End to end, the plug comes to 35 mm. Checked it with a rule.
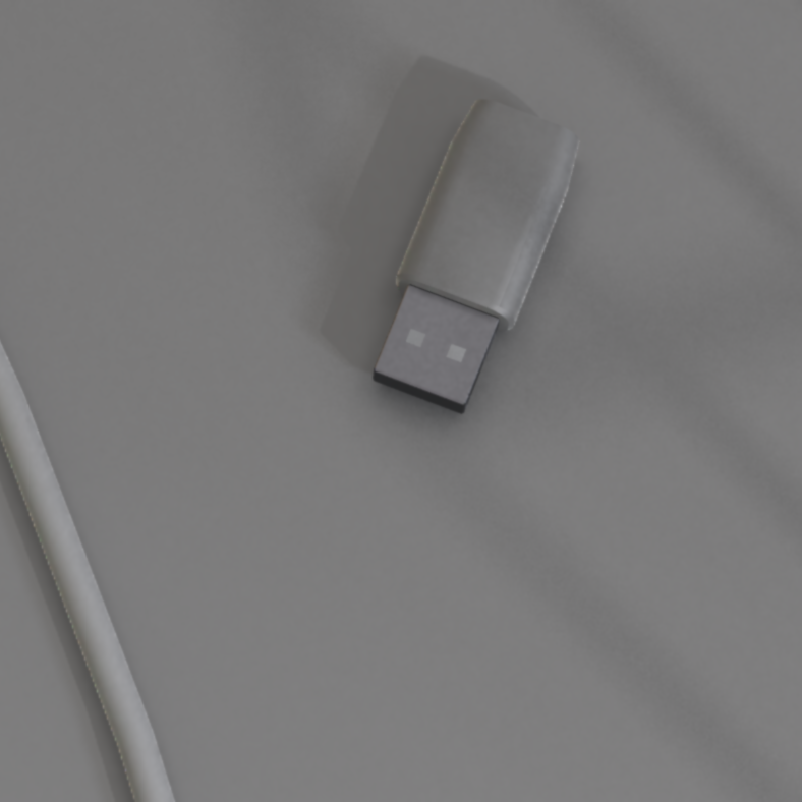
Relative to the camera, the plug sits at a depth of 546 mm.
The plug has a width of 14 mm.
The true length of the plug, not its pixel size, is 35 mm.
